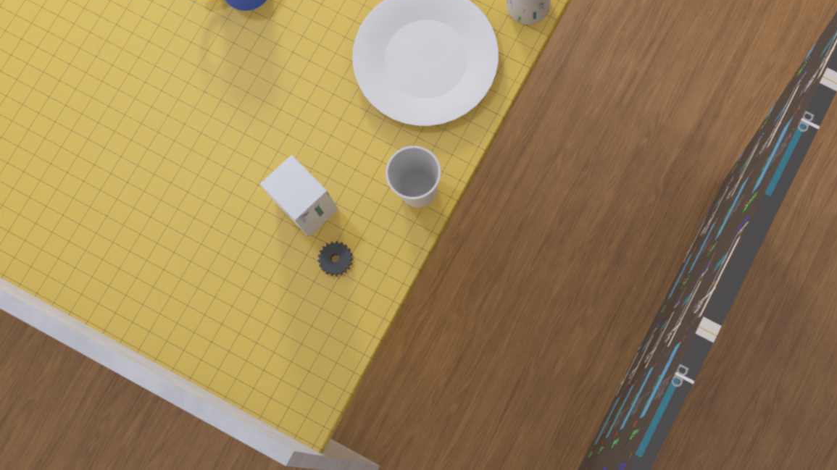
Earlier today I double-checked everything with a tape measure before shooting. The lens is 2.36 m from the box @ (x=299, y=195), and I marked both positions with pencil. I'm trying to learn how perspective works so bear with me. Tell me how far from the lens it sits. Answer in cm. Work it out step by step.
Distance from the camera = 236.0 cm, as given
There's nothing to calculate: the depth is 236.0 cm.
